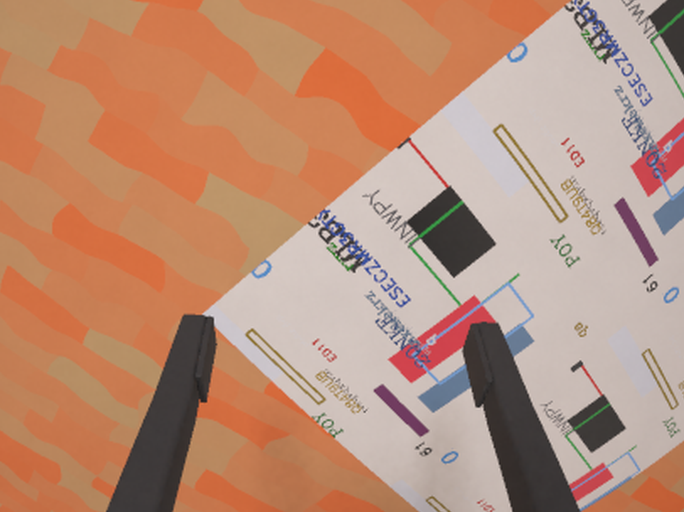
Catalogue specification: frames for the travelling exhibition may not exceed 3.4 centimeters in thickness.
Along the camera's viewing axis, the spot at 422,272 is 19.7 centimeters out.
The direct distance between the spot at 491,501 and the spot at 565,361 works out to 8.4 centimeters.
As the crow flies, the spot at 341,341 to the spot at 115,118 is 12.1 centimeters.
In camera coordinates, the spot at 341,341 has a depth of 20.7 centimeters.
